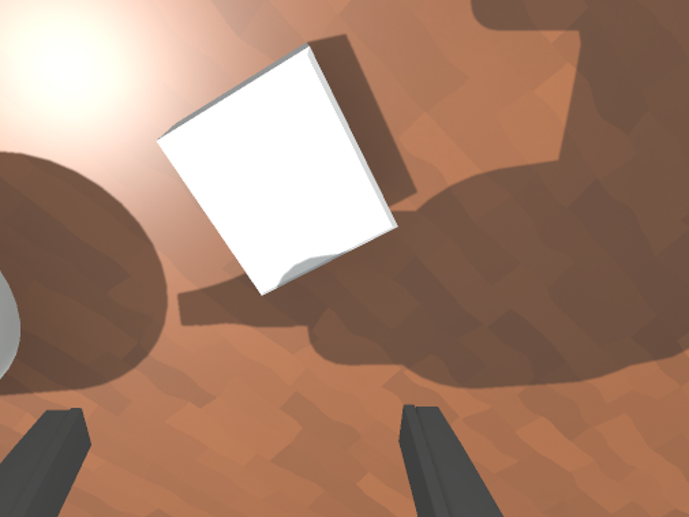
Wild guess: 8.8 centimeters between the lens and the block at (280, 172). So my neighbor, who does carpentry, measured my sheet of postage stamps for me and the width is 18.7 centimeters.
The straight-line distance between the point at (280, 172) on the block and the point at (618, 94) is 8.2 centimeters.
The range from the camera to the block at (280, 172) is 10.2 centimeters.
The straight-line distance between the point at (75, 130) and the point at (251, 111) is 4.8 centimeters.
